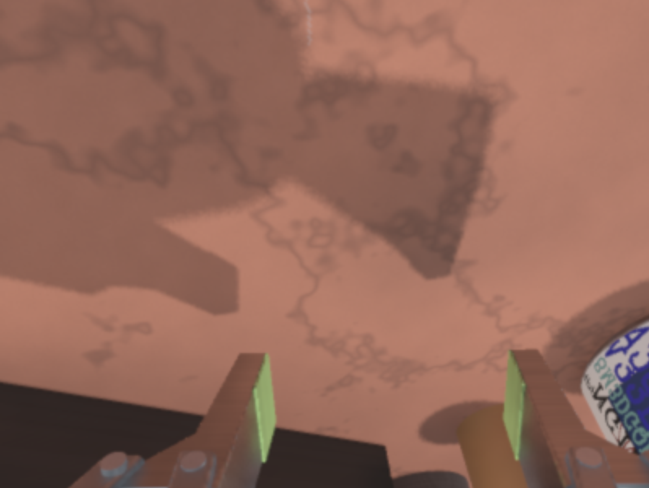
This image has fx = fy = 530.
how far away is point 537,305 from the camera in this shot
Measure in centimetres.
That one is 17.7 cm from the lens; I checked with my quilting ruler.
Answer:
17.7
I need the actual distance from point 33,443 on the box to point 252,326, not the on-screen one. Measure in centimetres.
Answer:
7
